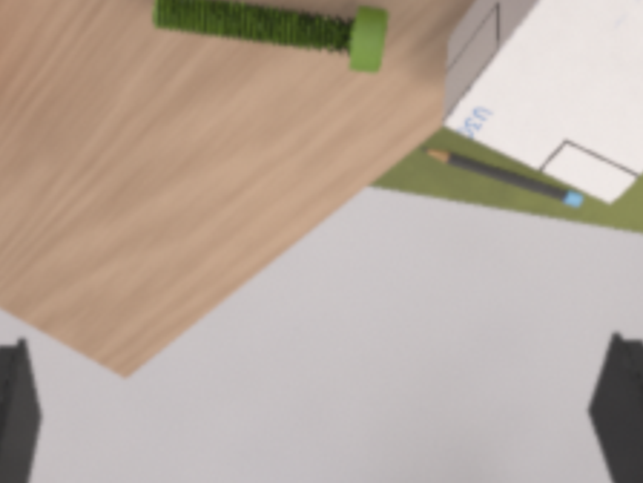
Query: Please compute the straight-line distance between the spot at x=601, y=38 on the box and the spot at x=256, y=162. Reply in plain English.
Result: Straight-line distance, the spot at x=601, y=38 on the box to the spot at x=256, y=162: 22.3 centimeters.
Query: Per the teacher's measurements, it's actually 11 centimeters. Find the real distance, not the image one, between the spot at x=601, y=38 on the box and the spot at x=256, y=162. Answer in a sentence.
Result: Measured point to point, the spot at x=601, y=38 on the box and the spot at x=256, y=162 are 11 centimeters apart.
